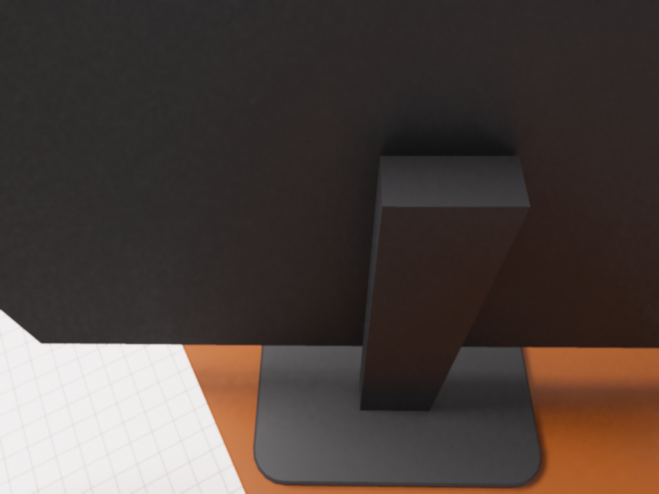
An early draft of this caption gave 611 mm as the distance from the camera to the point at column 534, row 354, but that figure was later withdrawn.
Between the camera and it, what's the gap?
Close to 466 mm.

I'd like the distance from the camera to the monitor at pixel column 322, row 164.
225 mm, roughly.

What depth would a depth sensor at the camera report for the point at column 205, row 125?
207 mm.

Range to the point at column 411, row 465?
Roughly 410 mm from the viewpoint.

